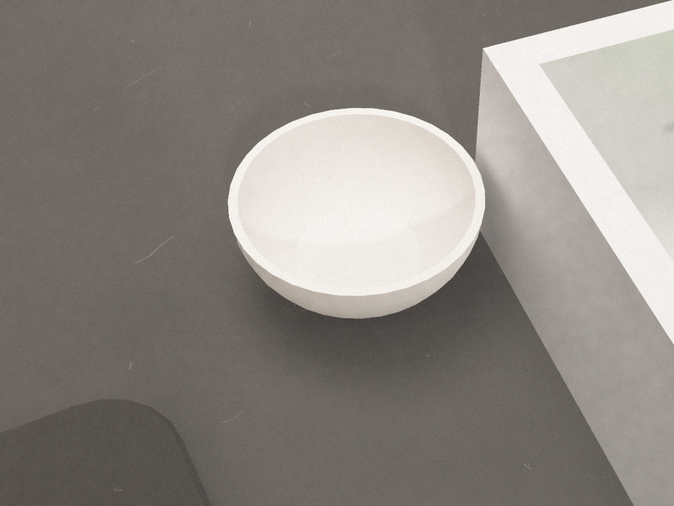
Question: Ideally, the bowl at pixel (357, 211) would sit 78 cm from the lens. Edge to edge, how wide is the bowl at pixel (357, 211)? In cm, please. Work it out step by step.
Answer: Depth ≈ 40.2 cm
Edges: (229, 213), (483, 213)
Span in the image = 483 - 229 = 254 px
Focal length ≈ 1280 px
True span = depth · span in the image / focal length = 40.2 · 254 / 1280 = 8.0 cm
